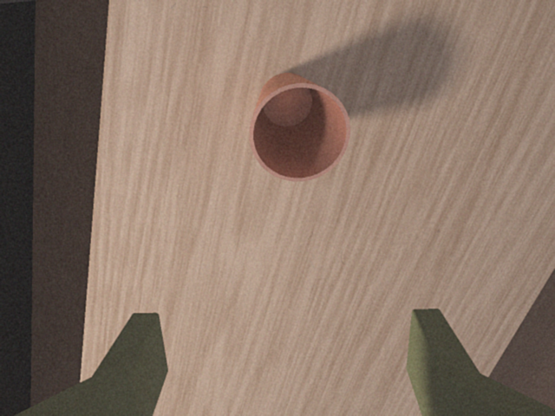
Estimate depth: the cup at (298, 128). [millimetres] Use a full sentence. The depth of the cup at (298, 128) is 430 mm.
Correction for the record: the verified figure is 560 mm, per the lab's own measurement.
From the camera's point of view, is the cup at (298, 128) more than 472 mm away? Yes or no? yes
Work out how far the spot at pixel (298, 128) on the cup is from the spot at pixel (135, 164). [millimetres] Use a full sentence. From the spot at pixel (298, 128) on the cup to the spot at pixel (135, 164) it is 216 mm.
